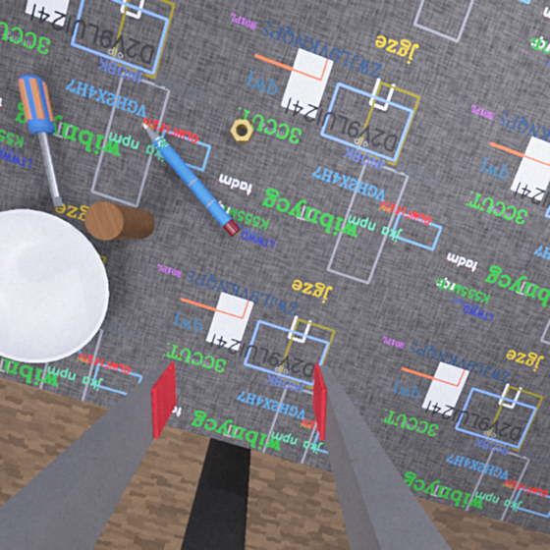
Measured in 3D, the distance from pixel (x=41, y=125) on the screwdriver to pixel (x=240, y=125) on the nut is 7 inches.
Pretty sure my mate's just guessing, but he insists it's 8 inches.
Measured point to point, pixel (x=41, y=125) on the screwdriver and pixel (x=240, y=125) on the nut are 7 inches apart.
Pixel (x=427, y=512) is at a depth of 52 inches.
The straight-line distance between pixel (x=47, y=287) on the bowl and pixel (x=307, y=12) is 15 inches.
